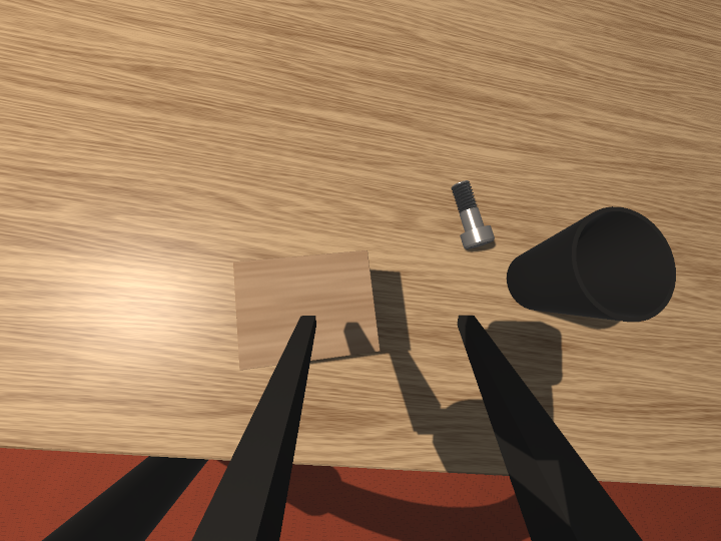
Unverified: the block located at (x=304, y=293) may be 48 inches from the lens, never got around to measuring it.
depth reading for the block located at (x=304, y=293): 7.3 inches.
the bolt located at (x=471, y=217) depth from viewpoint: 10.1 inches.
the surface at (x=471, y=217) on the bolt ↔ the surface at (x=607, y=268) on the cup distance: 4.1 inches.
